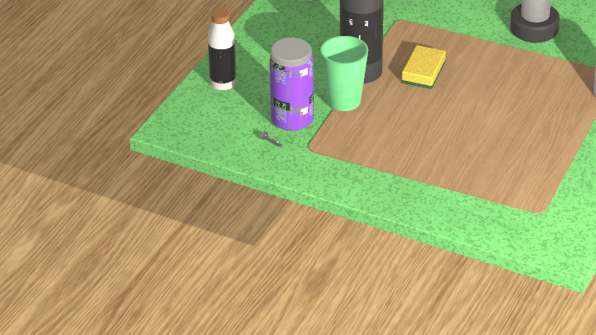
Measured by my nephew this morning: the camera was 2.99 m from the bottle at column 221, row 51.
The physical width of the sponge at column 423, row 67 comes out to 0.05 m.
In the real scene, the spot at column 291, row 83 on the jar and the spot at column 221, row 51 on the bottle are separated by 0.15 m, point to point.
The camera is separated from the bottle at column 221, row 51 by 2.99 m.
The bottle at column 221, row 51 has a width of 0.04 m.
